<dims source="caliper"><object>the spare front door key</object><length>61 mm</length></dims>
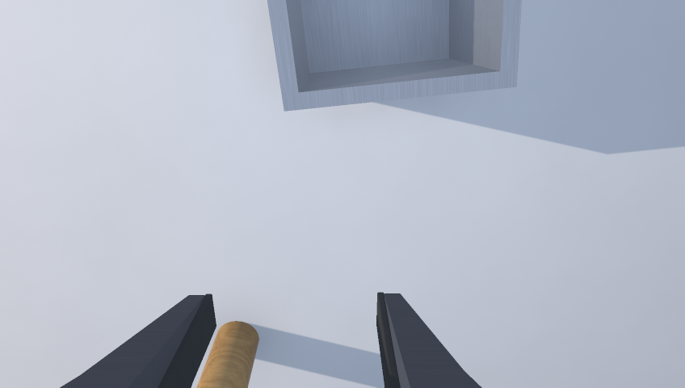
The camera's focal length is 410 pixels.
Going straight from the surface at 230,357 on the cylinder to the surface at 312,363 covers 78 mm.
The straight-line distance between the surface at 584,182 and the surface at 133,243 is 318 mm.
